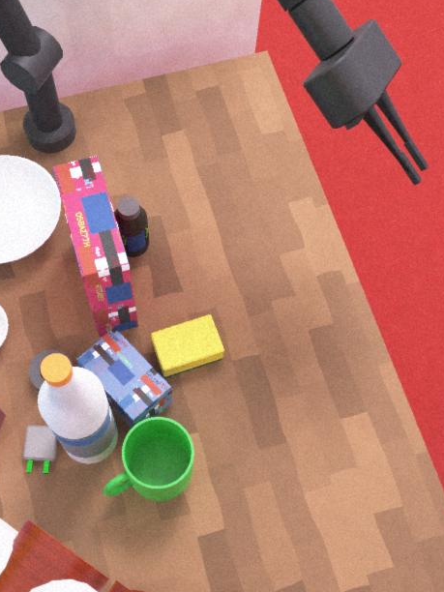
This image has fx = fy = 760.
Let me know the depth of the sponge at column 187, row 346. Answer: 103.9 centimetres.
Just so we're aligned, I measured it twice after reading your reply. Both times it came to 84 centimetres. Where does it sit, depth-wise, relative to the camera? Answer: 84 centimetres.
